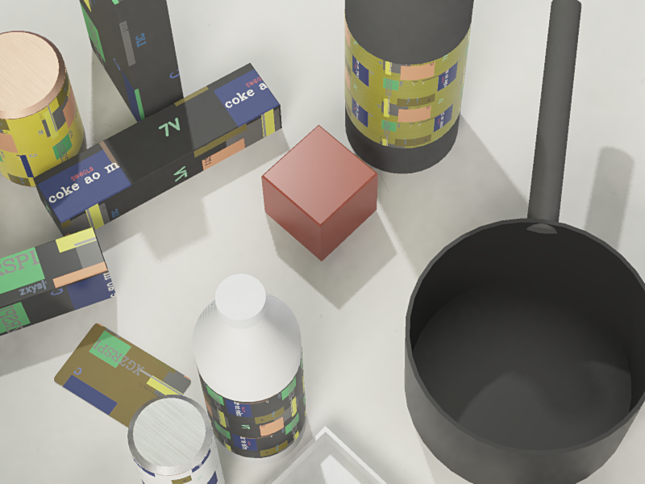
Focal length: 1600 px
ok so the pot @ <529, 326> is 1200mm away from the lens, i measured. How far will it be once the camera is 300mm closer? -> 900mm.
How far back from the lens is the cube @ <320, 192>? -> 1187mm.
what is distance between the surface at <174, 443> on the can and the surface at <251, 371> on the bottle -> 69mm.
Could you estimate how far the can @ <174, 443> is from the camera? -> 1022mm.
